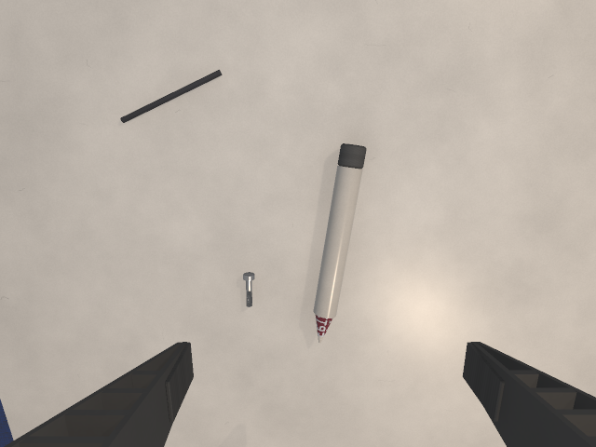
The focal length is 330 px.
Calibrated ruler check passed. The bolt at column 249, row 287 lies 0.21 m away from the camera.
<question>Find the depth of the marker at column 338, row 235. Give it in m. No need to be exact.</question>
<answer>0.19</answer>
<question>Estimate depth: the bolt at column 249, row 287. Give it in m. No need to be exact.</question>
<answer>0.21</answer>
